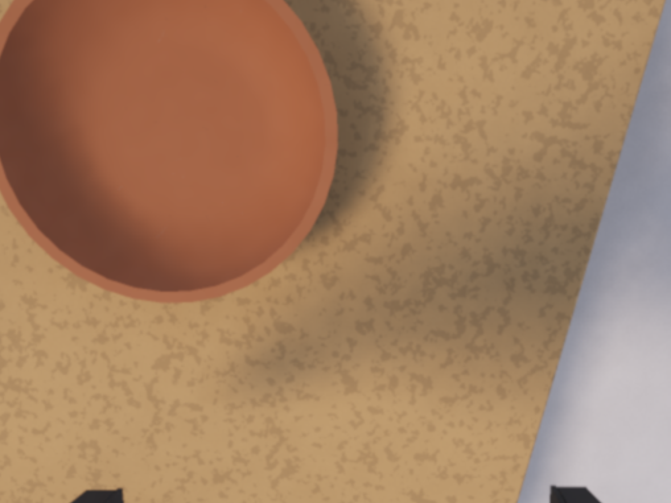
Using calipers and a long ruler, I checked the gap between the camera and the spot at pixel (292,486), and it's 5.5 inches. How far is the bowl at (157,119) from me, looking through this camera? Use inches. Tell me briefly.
Depth: 4.9 inches.
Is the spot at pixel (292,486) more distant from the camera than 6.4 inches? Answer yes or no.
no
